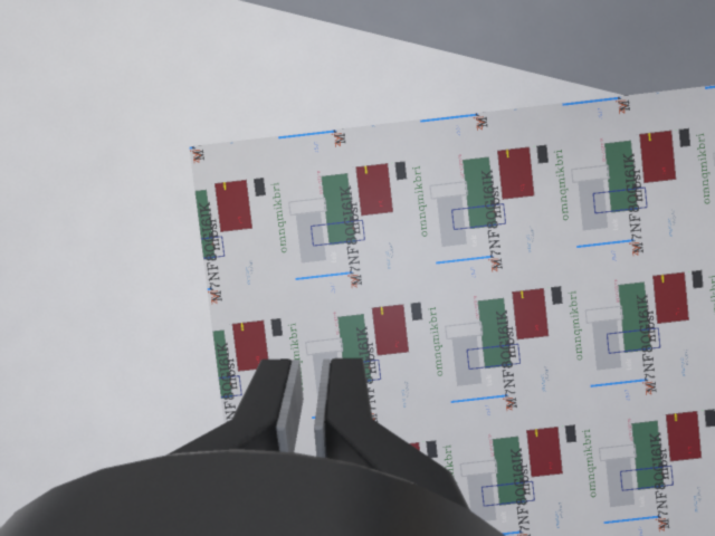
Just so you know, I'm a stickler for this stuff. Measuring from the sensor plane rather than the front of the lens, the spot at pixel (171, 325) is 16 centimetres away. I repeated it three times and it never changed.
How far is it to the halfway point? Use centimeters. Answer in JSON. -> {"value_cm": 8}
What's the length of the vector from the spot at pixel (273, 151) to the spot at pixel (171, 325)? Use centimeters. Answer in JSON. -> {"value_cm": 7.5}
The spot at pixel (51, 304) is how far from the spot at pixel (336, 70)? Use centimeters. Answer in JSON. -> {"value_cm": 13.6}
